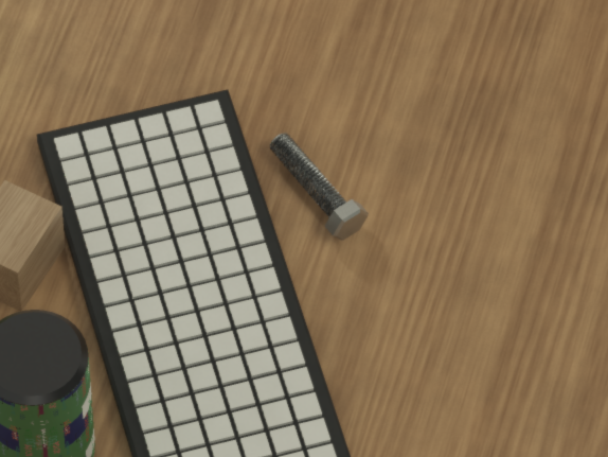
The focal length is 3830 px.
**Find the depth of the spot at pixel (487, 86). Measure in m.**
2.55

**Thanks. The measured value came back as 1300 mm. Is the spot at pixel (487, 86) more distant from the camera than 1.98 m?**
no

